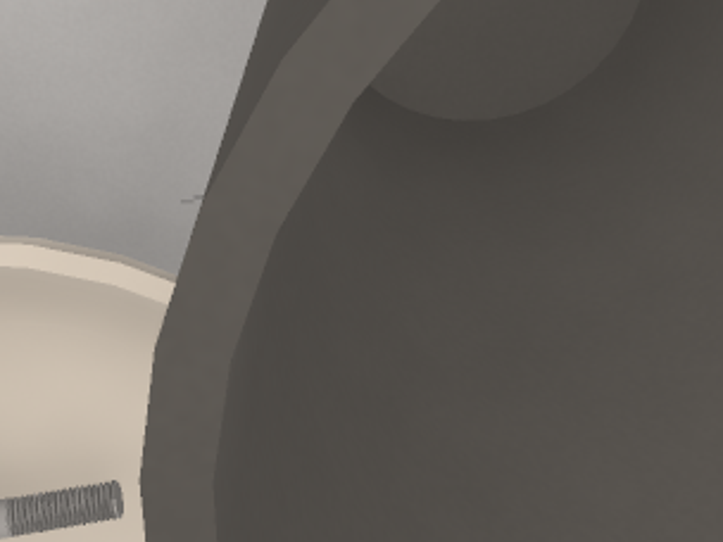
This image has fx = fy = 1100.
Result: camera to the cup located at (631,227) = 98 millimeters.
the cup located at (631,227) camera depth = 98 millimeters
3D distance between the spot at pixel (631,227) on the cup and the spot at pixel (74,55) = 60 millimeters
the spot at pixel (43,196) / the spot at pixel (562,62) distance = 59 millimeters
